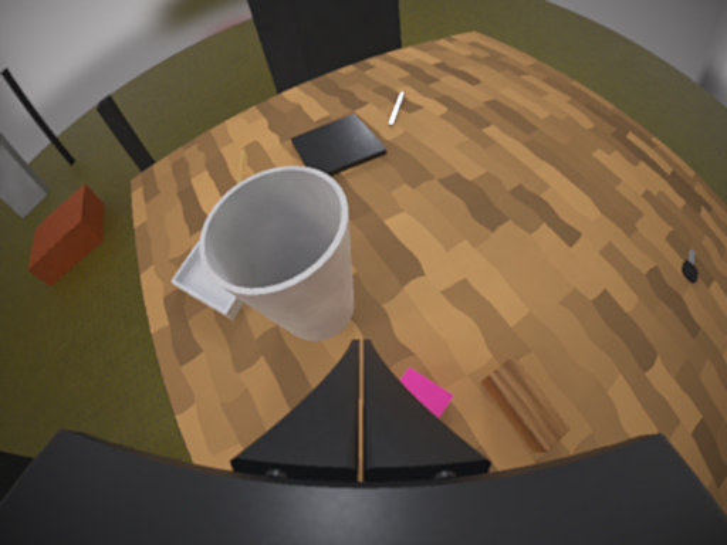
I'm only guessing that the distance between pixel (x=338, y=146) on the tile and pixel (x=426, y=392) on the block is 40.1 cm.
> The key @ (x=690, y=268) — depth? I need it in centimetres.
around 21.5 cm
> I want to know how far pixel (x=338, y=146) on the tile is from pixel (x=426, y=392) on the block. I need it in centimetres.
around 25.9 cm
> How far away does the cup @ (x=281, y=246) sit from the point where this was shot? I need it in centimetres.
around 22.5 cm
